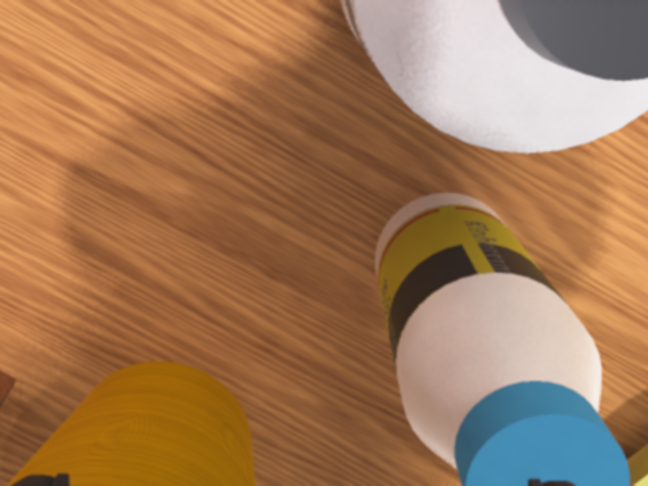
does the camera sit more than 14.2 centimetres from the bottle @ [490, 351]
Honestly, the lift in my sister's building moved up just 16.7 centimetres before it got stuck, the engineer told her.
yes
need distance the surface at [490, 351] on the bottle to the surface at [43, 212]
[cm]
~16.5 centimetres
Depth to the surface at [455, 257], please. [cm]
~21 centimetres
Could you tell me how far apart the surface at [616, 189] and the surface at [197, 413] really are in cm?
~15.2 centimetres
